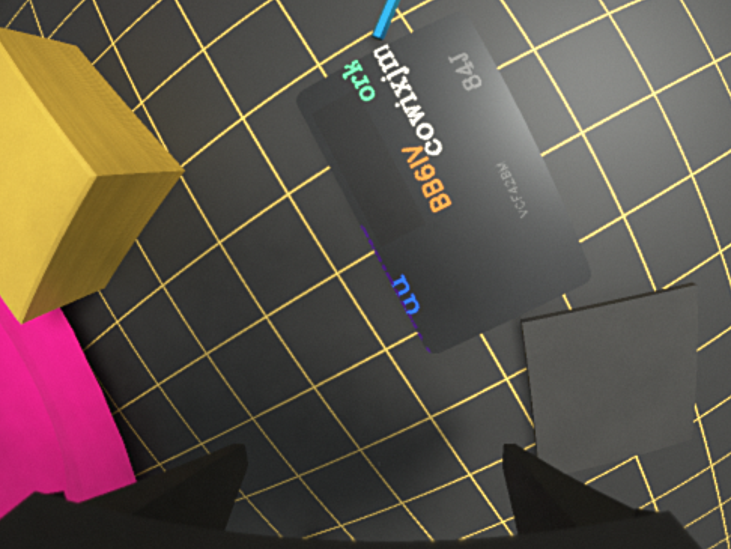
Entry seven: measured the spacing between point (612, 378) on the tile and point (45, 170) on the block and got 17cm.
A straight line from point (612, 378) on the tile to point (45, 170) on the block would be 17cm long.
